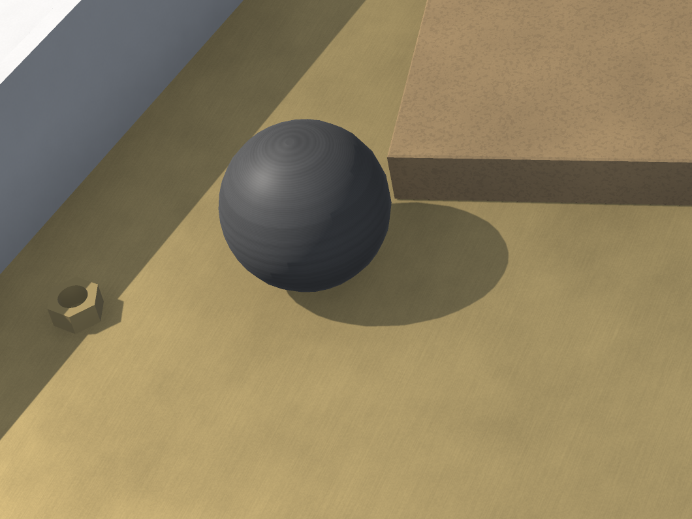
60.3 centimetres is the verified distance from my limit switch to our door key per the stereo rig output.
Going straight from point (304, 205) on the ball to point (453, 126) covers 9.4 centimetres.
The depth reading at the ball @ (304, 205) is 72.9 centimetres.
